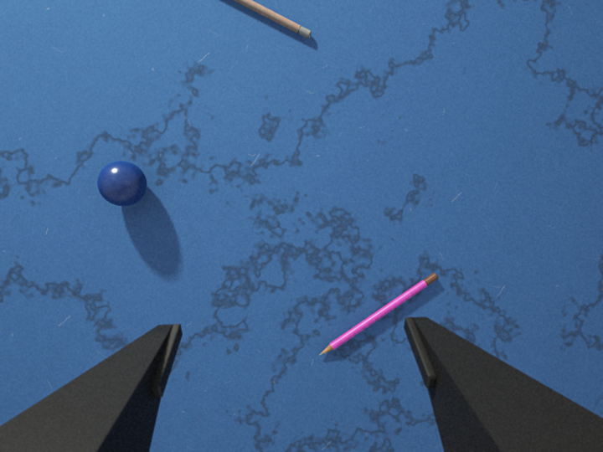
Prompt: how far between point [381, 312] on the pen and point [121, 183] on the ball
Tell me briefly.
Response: ~11.1 inches

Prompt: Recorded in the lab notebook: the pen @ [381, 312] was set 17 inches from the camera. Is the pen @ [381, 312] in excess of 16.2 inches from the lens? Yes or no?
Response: yes

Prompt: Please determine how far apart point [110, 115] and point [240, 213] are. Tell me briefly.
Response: 6.9 inches

